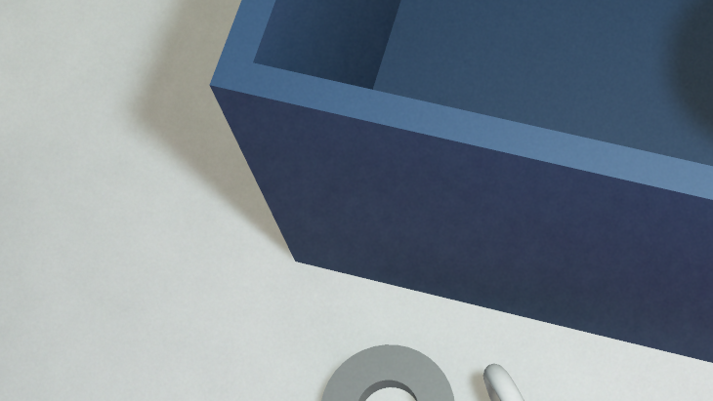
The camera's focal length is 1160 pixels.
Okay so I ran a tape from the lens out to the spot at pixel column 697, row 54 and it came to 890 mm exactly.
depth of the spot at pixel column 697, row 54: 890 mm
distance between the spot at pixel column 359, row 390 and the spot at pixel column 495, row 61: 281 mm
